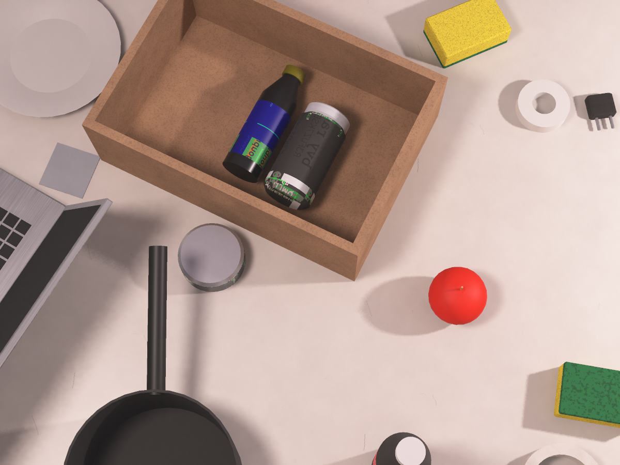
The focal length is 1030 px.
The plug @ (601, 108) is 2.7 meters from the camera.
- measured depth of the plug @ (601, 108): 2.7 meters
